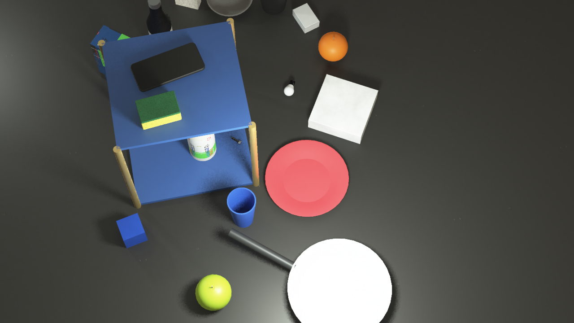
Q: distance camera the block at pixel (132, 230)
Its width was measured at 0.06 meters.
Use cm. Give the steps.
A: Real span ~ 6.0 cm (given)
Edges: (121, 234), (142, 226)
Apparent span = sqrt((142 - 121)**2 + (234 - 226)**2) = 22 px
Focal length ~ 960 px
Distance = focal length * real span / apparent span = 960 * 6.0 / 22 = 261.8 cm
